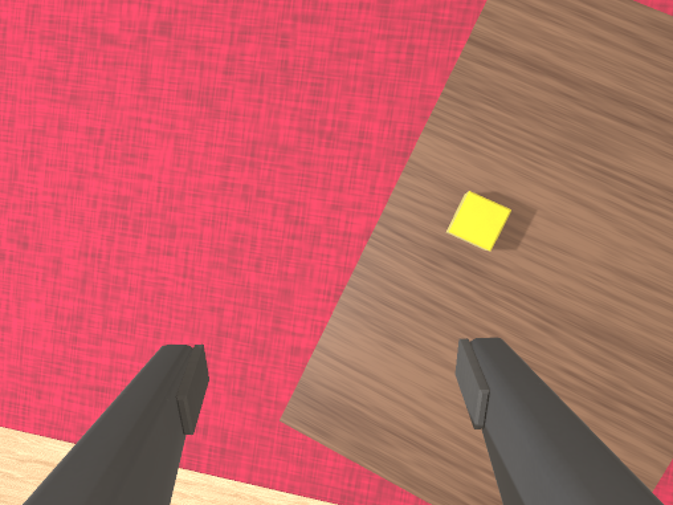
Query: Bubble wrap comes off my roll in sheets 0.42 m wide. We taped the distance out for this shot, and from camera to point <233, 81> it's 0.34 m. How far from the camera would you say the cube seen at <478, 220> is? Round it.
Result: 0.3 m
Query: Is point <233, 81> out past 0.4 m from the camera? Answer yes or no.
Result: no
